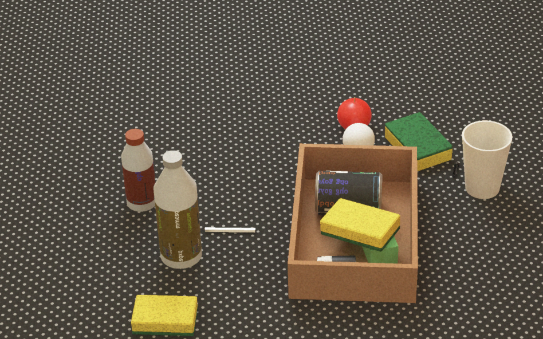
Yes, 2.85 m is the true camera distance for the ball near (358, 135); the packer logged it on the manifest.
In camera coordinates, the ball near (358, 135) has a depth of 2.85 m.
